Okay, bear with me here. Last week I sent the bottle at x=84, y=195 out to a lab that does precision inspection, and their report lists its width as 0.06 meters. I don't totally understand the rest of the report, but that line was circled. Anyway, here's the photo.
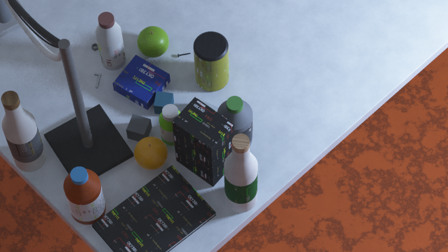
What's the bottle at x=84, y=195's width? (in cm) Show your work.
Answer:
Actual span = 6.0 cm (your figure)
So the width is 6.0 cm.
